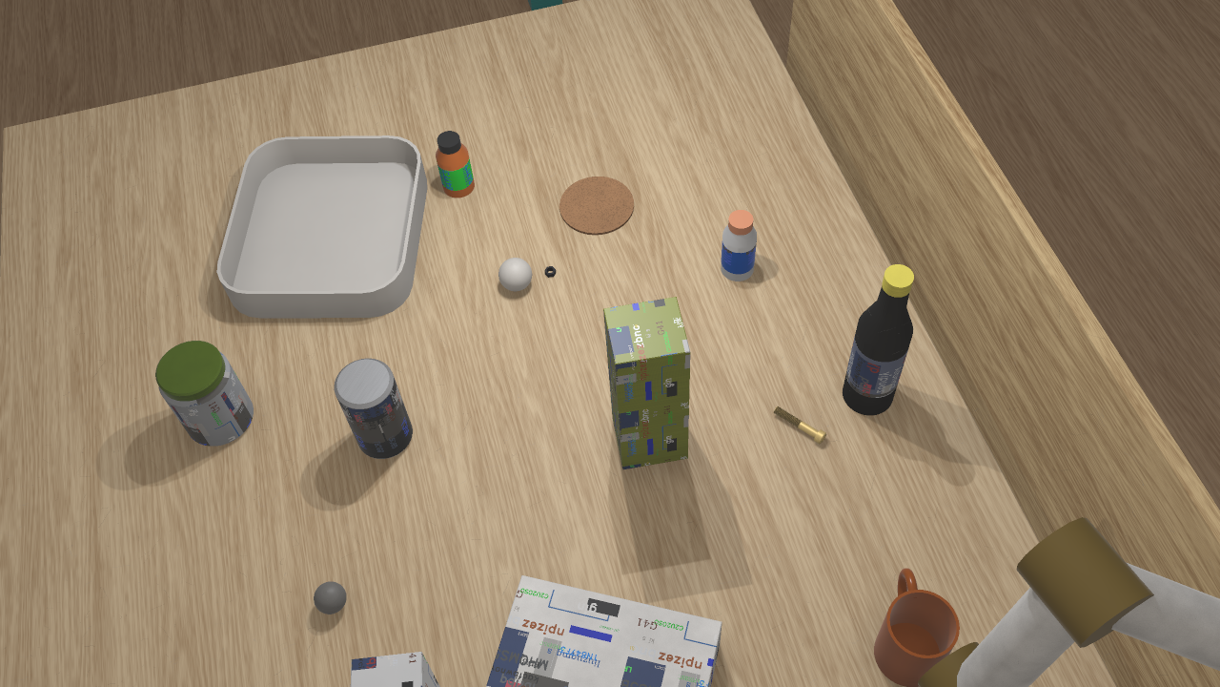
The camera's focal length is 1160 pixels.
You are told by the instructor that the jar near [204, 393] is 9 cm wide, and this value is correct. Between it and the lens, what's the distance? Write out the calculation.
Real size ≈ 9.0 cm (from the question)
Endpoints: (174, 413), (235, 372)
Size in the image = √((235 - 174)² + (413 - 372)²) = 73 px
Depth = focal length × real size / size in the image = 1160 × 9.0 / 73 = 143.0 cm
